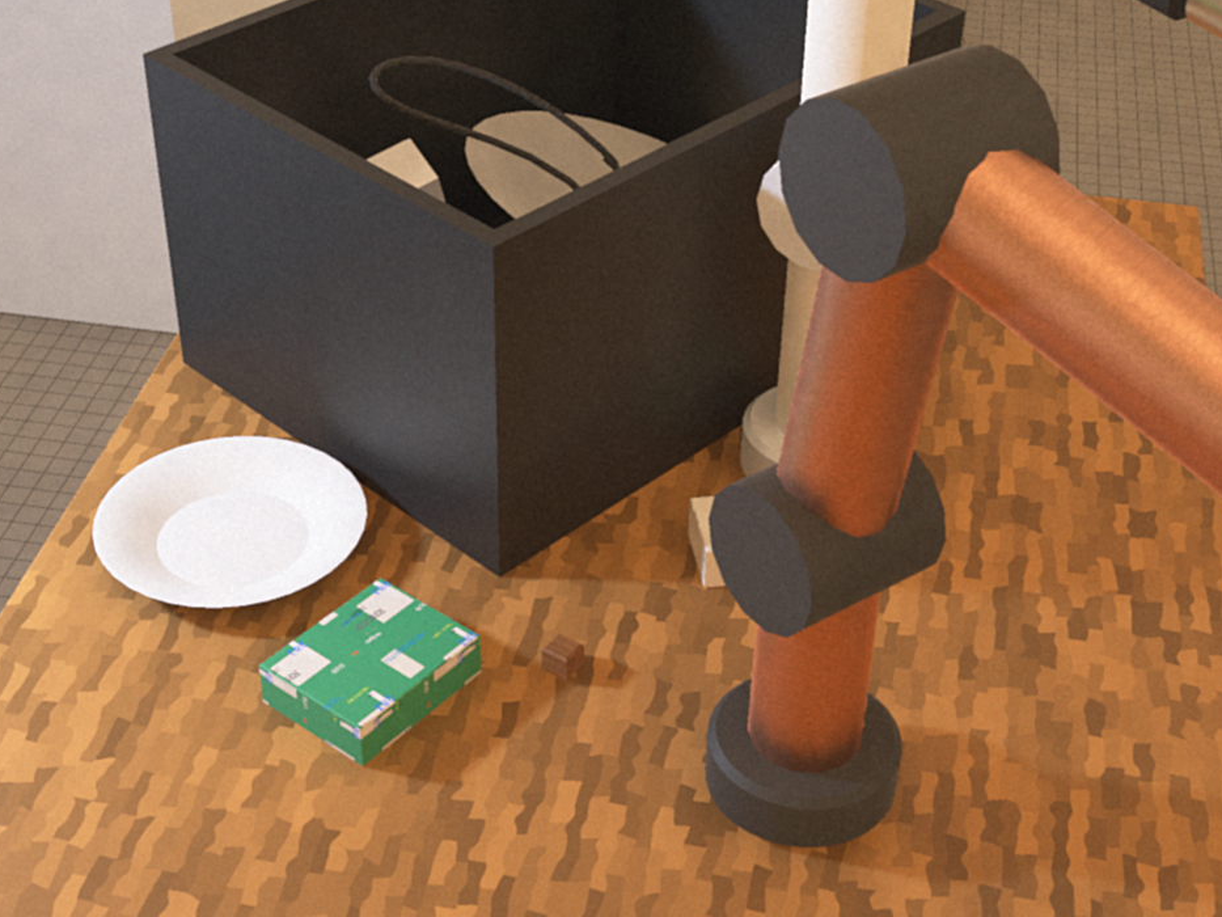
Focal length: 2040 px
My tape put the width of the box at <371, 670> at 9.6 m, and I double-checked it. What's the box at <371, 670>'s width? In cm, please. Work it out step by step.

9.6 m can't be right, so I'll go by the picture.
Distance from the camera ≈ 107.3 cm
Edge pixels: (299, 725), (439, 613)
Size in the image = √((439 − 299)² + (725 − 613)²) = 179 px
Real size = distance from the camera × size in the image / focal length = 107.3 × 179 / 2040 = 9.4 cm
